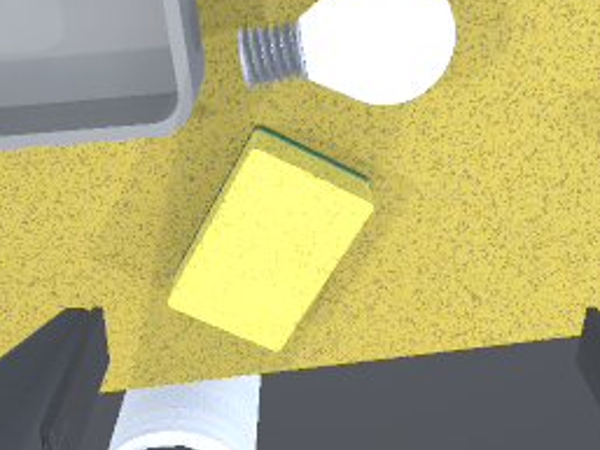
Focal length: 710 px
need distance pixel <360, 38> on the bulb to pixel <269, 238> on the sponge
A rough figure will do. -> It's about 11 cm.
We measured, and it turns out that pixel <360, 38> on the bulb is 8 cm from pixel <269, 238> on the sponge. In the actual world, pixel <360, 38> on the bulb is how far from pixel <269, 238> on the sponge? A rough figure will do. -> 8 cm
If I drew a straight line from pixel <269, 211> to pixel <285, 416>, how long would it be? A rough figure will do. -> It comes to 76 cm.
